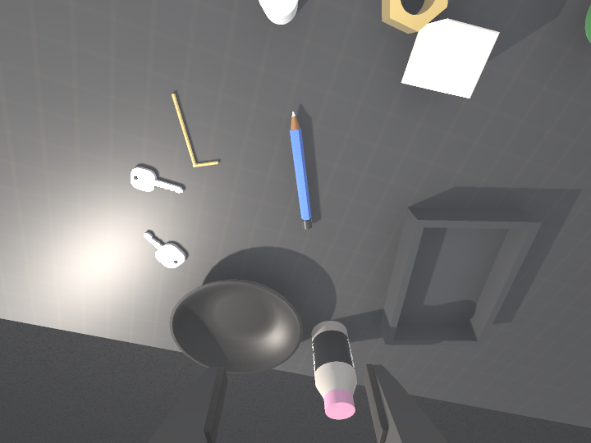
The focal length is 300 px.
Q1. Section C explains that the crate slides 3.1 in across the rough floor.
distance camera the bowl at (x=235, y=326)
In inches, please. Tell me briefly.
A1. Around 14.4 in.

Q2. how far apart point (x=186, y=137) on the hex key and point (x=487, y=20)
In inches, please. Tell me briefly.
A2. Straight line: 9.9 in.

